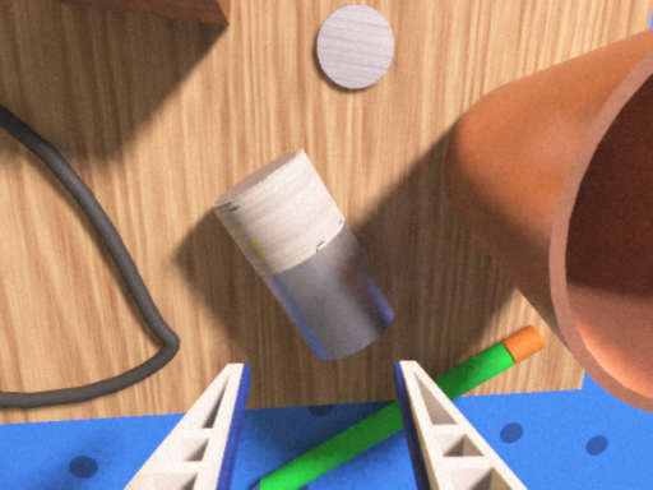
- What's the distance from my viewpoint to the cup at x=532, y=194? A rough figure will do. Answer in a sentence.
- The distance from the camera to the cup at x=532, y=194 is 0.09 m.
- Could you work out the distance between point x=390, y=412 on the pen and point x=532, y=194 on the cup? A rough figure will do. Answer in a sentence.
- Between point x=390, y=412 on the pen and point x=532, y=194 on the cup, the distance is 0.12 m.
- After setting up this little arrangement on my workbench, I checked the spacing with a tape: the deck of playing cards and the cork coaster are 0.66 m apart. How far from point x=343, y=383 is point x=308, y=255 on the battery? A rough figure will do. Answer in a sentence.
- A string stretched from point x=308, y=255 on the battery to point x=343, y=383 would measure 0.07 m.
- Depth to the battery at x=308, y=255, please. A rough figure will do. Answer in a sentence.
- The battery at x=308, y=255 is at a depth of 0.14 m.
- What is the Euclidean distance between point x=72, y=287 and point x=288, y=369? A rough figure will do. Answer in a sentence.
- The distance from point x=72, y=287 to point x=288, y=369 is 0.08 m.
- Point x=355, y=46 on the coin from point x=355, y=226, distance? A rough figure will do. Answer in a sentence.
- In the real scene, point x=355, y=46 on the coin and point x=355, y=226 are separated by 0.06 m, point to point.
